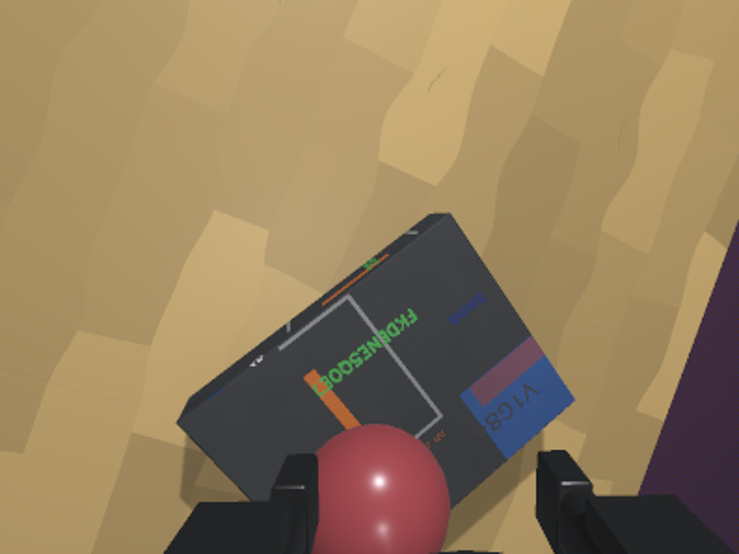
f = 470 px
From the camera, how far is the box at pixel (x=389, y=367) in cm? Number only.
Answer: 19.8
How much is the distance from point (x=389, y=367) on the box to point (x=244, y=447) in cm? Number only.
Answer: 6.6
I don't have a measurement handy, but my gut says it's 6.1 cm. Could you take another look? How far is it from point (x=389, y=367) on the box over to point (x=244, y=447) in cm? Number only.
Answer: 6.6
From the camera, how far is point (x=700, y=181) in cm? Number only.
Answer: 25.1
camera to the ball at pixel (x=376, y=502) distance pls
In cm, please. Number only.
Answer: 14.7
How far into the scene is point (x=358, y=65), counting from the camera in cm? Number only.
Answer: 21
